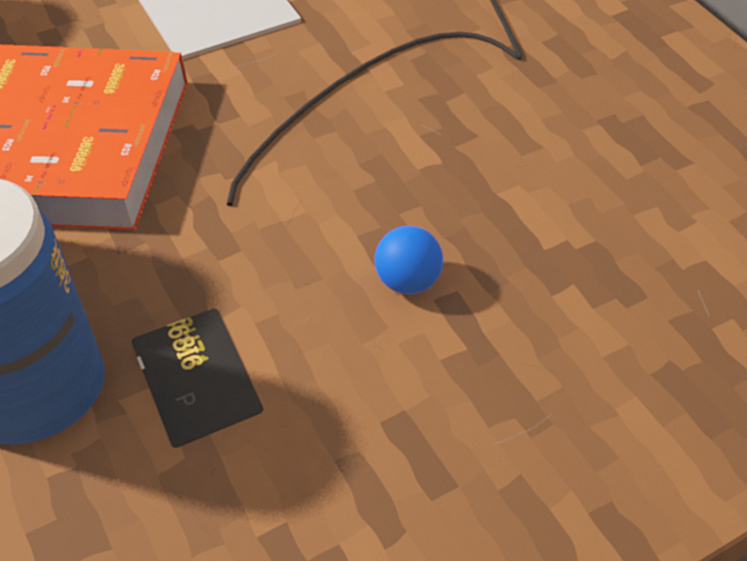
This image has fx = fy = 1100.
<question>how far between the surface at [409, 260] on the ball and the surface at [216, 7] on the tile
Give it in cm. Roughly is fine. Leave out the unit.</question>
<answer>35</answer>
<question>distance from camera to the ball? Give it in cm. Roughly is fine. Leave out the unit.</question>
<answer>67</answer>
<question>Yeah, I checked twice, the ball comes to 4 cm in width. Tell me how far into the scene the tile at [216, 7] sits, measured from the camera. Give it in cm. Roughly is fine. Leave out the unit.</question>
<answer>86</answer>
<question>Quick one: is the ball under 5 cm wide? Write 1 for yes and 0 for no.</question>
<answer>1</answer>
